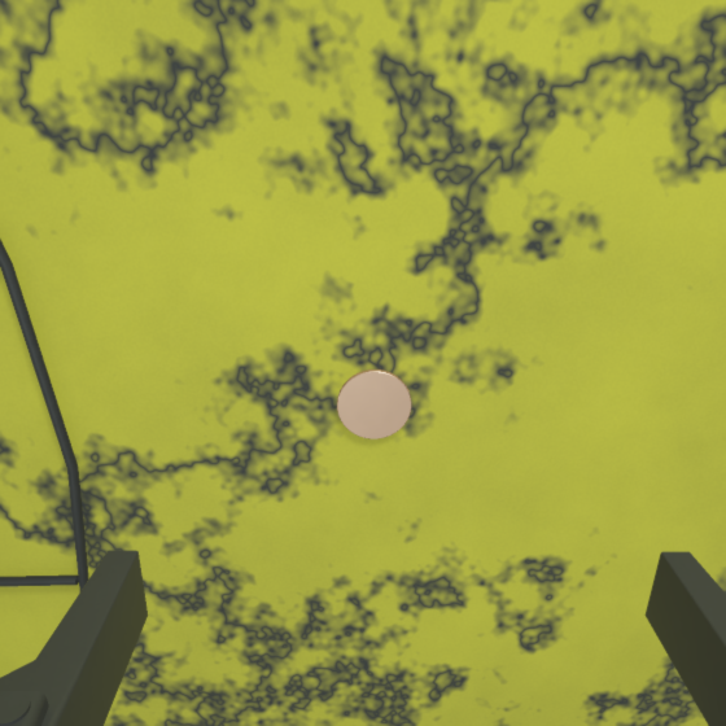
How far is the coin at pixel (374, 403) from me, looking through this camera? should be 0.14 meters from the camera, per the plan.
About 0.181 meters from the camera.
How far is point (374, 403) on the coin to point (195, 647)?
Looks like 0.111 meters.
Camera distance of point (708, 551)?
About 0.204 meters from the camera.
